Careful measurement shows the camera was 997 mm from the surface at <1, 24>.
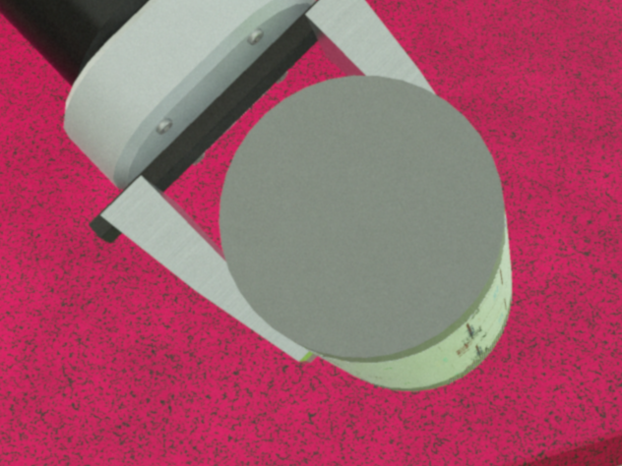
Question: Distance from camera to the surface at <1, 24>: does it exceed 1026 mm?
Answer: no

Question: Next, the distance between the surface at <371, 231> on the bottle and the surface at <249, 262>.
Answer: ~25 mm

